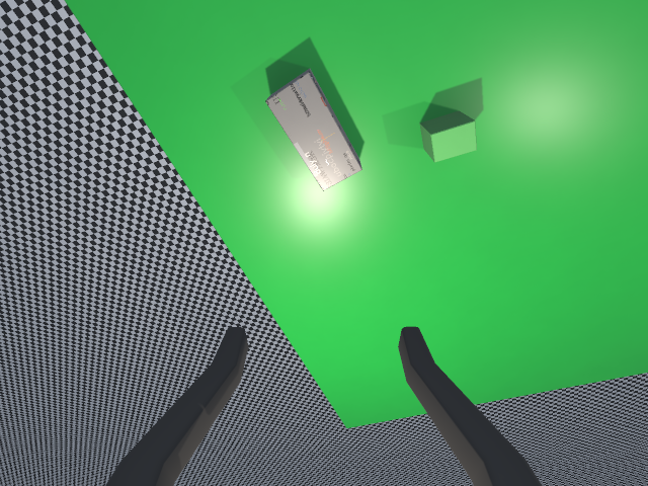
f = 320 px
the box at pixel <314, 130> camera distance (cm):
33
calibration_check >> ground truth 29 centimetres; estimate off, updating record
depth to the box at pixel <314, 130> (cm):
29
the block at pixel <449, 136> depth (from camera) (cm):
28
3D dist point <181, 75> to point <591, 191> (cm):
44
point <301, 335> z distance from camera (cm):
49
